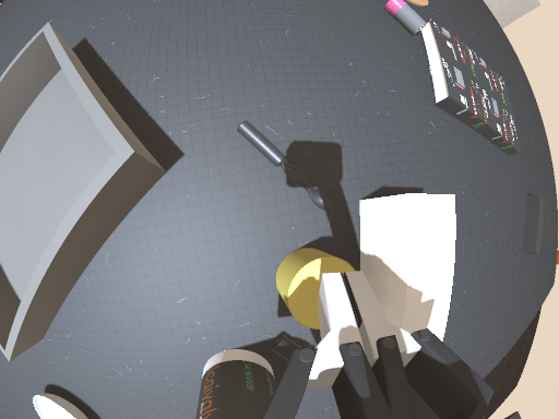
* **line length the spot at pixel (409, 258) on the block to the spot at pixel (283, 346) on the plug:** 10cm.
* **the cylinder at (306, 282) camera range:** 12cm.
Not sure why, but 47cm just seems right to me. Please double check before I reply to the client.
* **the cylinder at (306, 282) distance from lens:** 12cm.
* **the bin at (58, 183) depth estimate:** 12cm.
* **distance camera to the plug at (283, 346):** 14cm.
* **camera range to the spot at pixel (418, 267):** 12cm.
